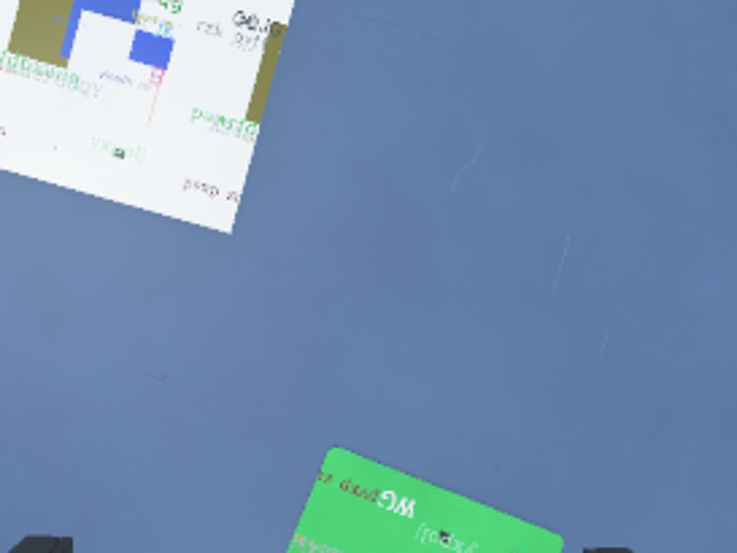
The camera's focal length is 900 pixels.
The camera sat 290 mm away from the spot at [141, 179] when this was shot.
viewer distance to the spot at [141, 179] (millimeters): 290
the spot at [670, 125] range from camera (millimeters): 312
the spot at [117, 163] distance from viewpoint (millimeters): 289
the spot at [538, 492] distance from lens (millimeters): 306
